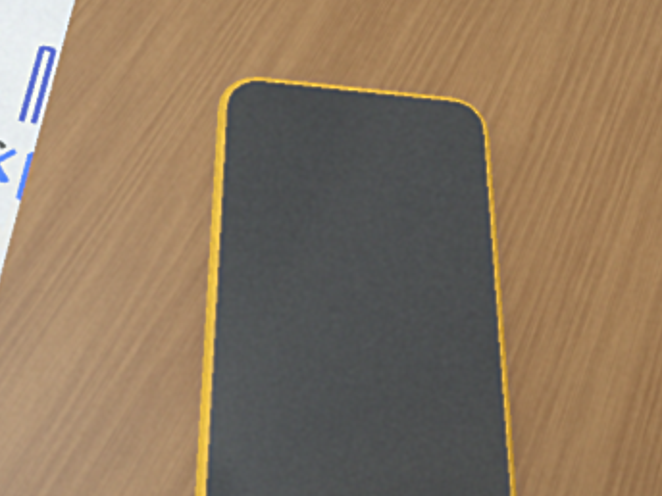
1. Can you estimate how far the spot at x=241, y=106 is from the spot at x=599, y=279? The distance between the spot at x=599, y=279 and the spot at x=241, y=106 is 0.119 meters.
0.119 meters
